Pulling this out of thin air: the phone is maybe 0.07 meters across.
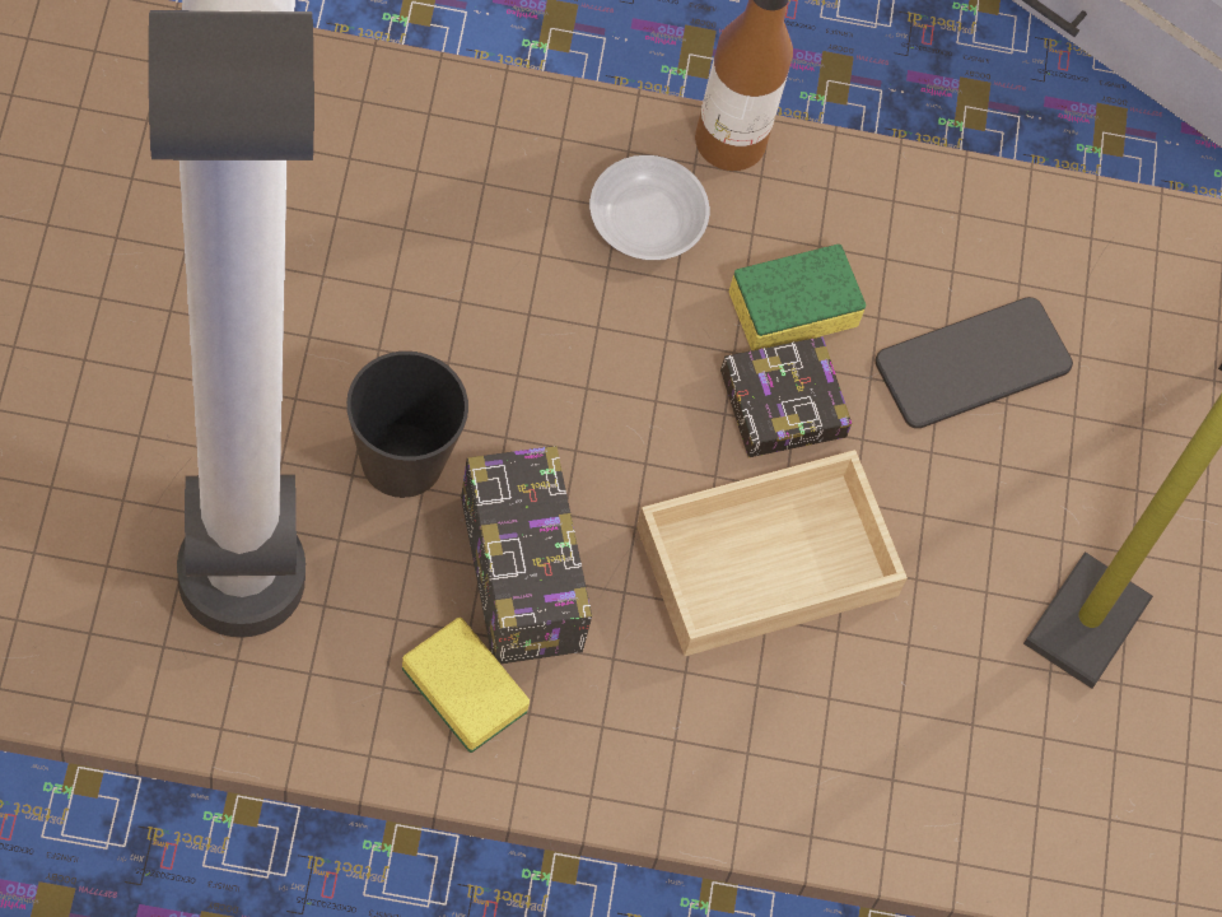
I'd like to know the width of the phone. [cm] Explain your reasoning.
Depth ≈ 239.9 cm
Endpoints: (958, 320), (988, 402)
Apparent size = sqrt((988 - 958)^2 + (402 - 320)^2) = 87 px
Focal length ≈ 2980 px
Actual size = depth * apparent size / focal length = 239.9 * 87 / 2980 = 7.0 cm
